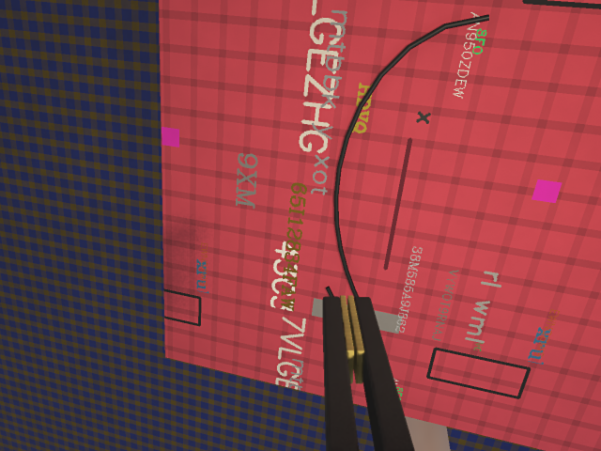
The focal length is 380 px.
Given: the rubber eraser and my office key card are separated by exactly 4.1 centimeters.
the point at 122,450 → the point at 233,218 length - 173.7 centimeters.
